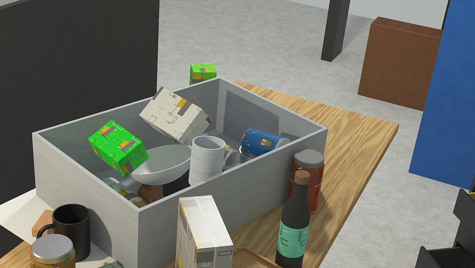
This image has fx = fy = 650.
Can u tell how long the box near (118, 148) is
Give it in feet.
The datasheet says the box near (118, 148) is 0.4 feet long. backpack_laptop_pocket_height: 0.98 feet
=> 0.4
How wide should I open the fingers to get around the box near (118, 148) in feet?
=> 0.3
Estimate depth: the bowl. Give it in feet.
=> 4.9
